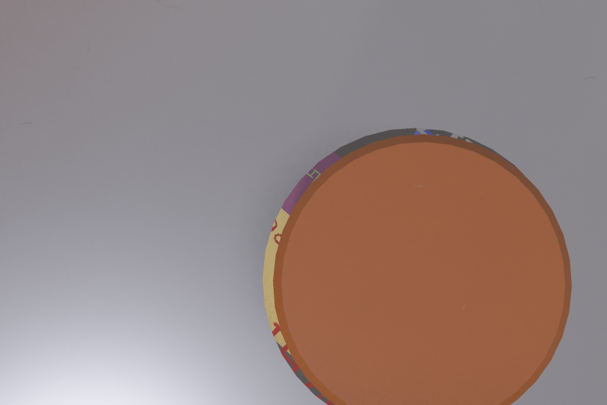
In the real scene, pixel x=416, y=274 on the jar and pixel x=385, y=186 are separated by 22 millimeters, point to point.
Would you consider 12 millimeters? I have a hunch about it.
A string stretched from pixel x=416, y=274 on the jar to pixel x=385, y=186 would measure 22 millimeters.
